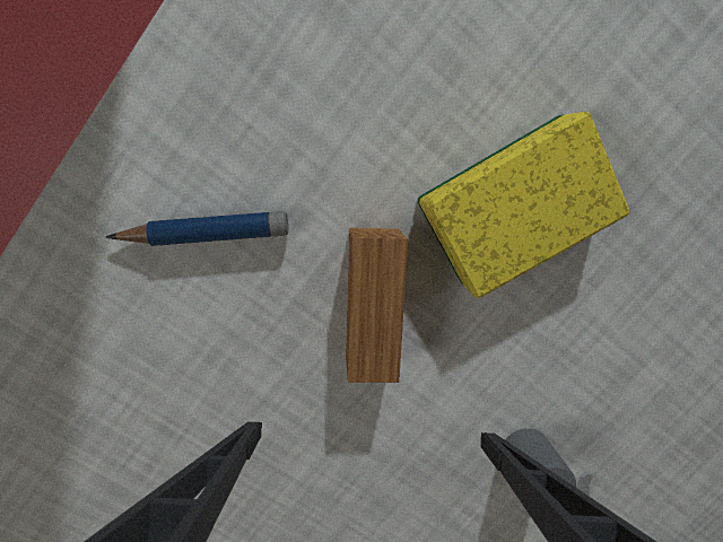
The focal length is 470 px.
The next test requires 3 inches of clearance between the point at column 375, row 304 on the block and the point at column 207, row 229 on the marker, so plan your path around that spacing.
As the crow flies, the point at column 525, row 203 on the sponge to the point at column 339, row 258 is 4 inches.
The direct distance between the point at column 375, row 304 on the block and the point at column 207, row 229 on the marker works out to 4 inches.
